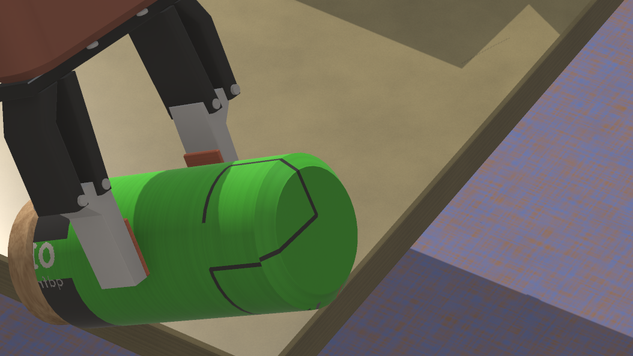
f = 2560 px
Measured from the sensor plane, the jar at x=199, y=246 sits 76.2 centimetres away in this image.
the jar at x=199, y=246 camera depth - 76.2 centimetres
